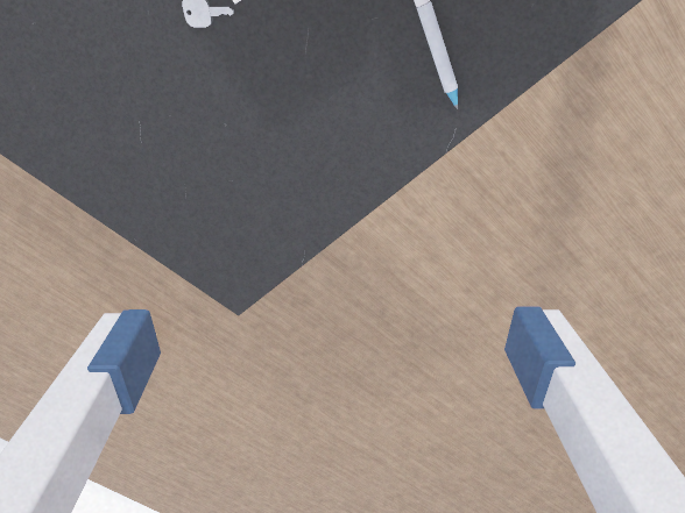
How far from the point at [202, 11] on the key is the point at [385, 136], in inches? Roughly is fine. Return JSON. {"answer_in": 7}
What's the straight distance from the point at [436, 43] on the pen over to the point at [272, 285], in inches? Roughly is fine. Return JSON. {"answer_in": 13}
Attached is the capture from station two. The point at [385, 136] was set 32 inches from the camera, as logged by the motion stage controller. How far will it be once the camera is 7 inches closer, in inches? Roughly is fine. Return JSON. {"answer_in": 25}
